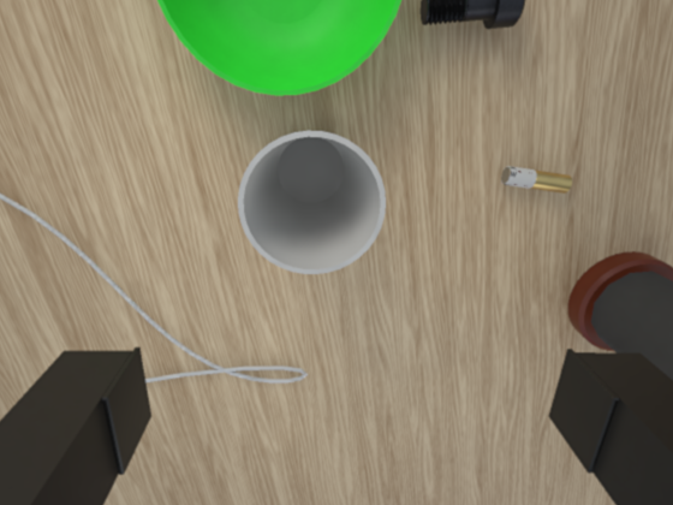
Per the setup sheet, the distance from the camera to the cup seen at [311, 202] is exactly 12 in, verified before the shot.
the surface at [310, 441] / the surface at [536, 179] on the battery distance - 11 in
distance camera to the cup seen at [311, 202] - 12 in
